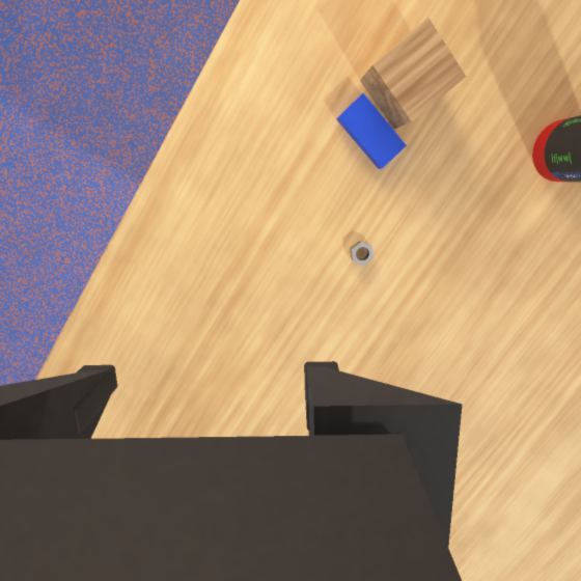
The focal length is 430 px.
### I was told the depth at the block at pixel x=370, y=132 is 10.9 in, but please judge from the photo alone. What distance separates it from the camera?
Maybe 12.1 in.

